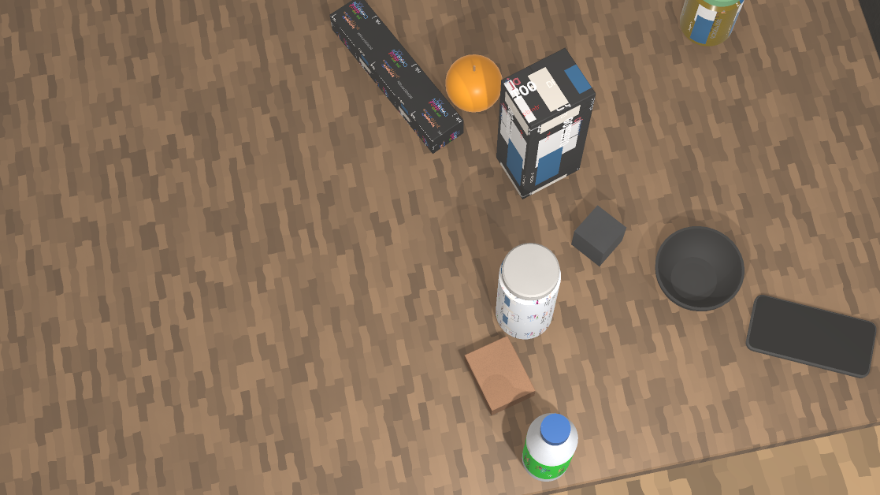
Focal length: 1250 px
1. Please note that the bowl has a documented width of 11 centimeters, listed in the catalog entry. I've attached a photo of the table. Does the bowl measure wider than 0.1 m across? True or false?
True.
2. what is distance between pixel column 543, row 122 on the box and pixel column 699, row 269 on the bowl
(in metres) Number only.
0.31
